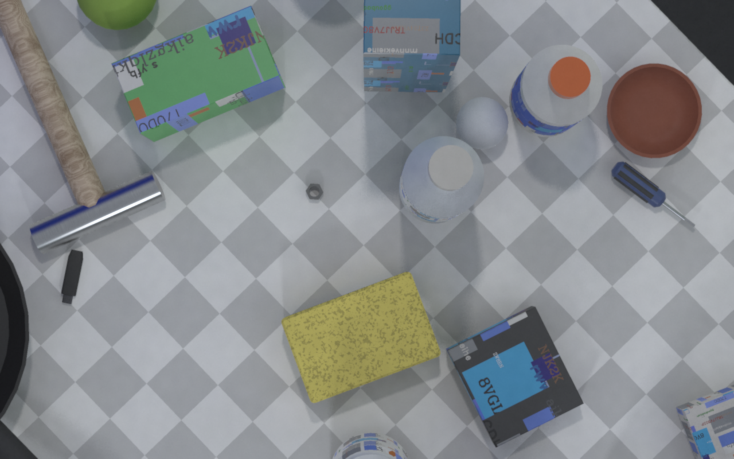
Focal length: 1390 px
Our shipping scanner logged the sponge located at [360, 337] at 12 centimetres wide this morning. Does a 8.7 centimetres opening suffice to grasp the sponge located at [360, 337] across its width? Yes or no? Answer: No
